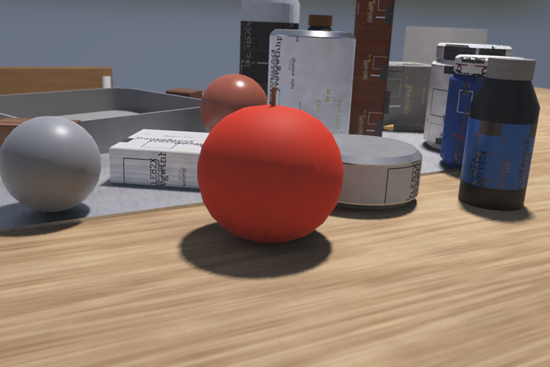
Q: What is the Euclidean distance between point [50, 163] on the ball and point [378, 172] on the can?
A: around 19.5cm
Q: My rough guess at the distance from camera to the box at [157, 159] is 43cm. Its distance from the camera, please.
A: around 39.3cm
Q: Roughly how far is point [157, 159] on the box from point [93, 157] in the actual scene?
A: around 7cm
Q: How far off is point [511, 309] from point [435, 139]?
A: around 33.5cm
